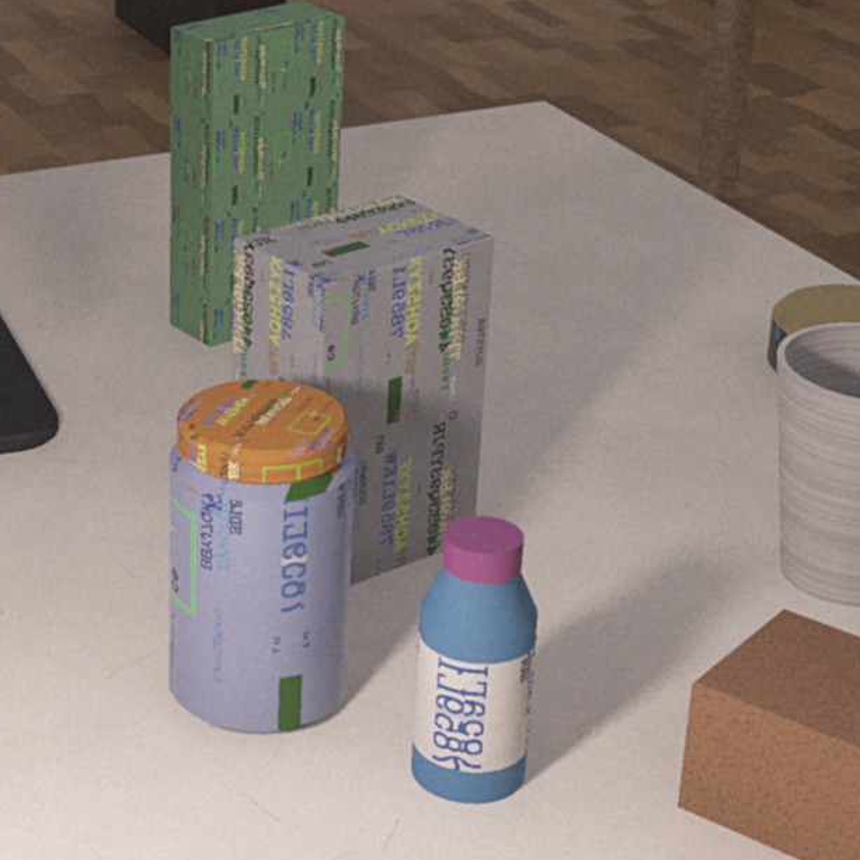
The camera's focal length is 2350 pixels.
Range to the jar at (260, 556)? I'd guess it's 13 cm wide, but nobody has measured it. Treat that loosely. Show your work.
Physical span ≈ 7.2 cm
Endpoints: (169, 555), (350, 558)
Span in the image = √((350 - 169)² + (558 - 555)²) = 181 px
Distance = focal length · physical span / span in the image = 2350 · 7.2 / 181 = 93.5 cm
